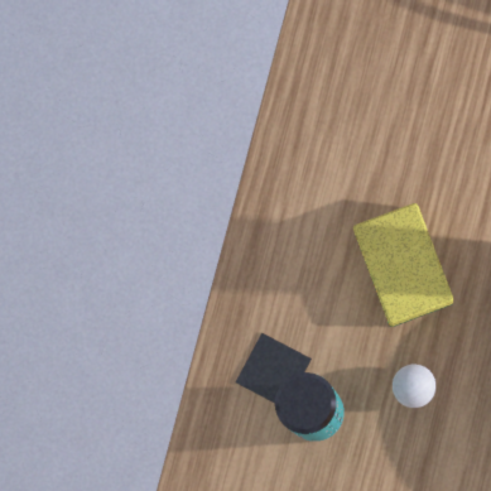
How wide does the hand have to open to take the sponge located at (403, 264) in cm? 6
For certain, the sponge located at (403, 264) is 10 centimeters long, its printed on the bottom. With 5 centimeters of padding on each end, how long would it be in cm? 20
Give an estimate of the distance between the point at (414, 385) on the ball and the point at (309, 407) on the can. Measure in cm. 13
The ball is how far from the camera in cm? 174
